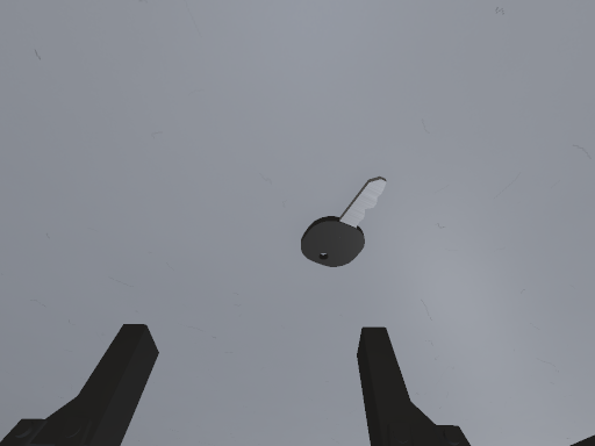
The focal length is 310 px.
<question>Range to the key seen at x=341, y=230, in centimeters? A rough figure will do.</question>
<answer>12</answer>
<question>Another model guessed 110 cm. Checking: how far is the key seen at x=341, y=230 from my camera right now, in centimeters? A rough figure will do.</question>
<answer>12</answer>
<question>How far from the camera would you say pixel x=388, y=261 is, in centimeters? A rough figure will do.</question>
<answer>14</answer>
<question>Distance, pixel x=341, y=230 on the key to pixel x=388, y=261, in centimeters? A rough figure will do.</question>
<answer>3</answer>
